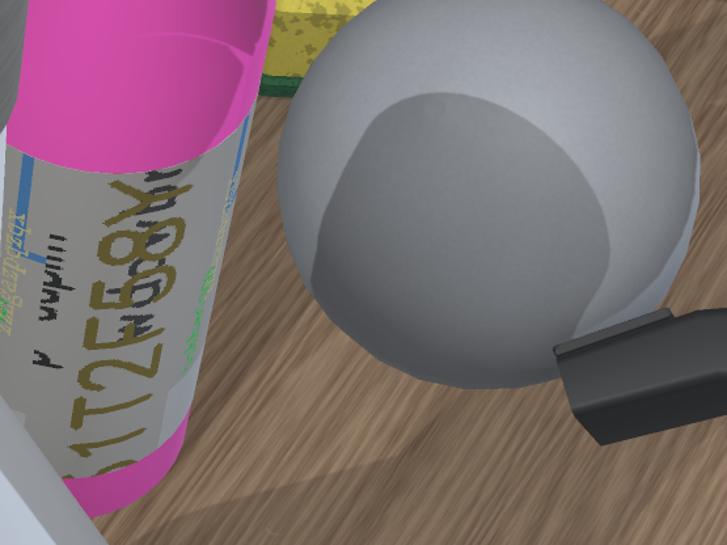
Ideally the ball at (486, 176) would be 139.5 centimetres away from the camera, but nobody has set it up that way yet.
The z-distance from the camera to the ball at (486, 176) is 38.5 centimetres.
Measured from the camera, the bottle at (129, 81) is 42.4 centimetres away.
